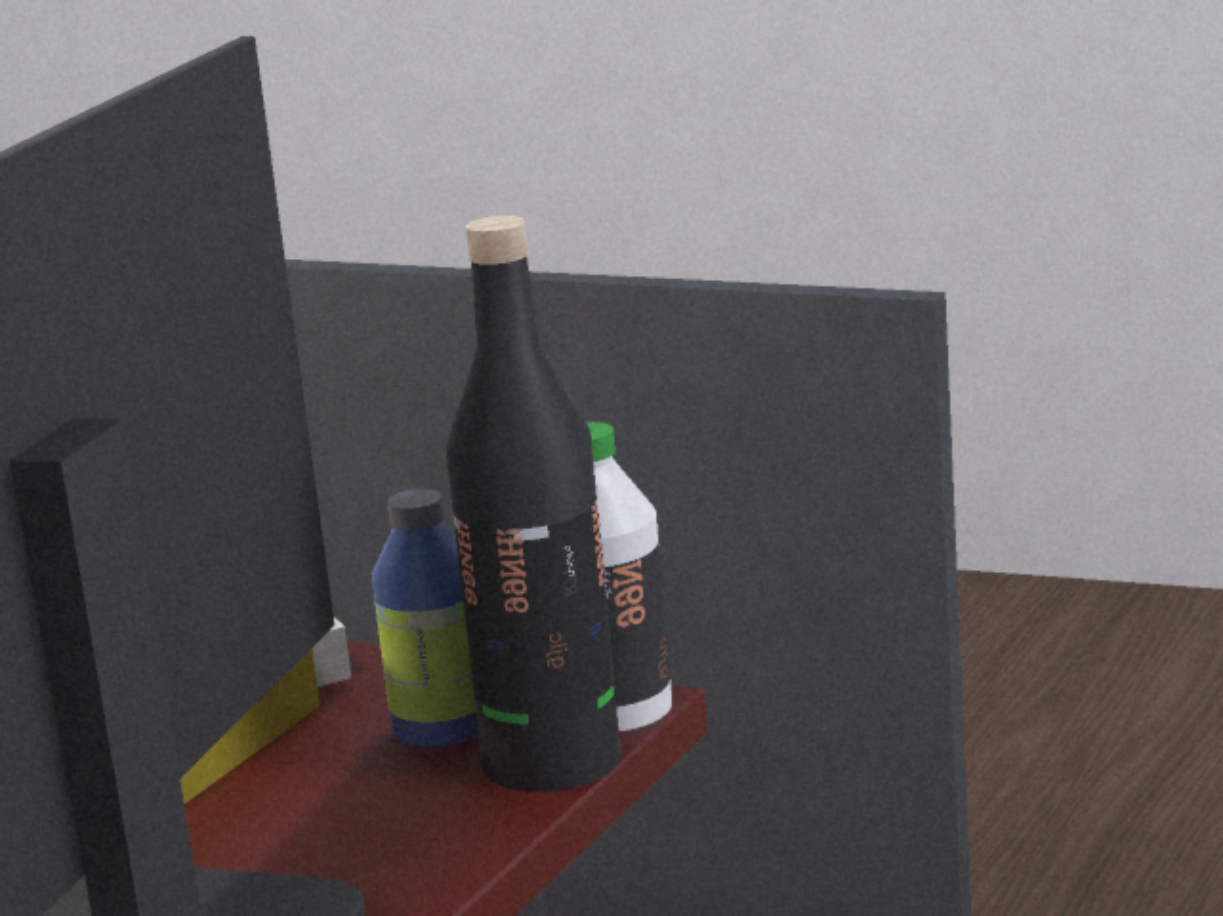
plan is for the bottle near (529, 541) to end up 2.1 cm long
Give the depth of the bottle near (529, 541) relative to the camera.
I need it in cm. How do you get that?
Actual size ≈ 30.6 cm
Opposite edges: (493, 216), (556, 789)
Apparent size = √((556 − 493)² + (789 − 216)²) = 576 px
Focal length ≈ 2640 px
Depth = focal length × actual size / apparent size = 2640 × 30.6 / 576 = 140.2 cm
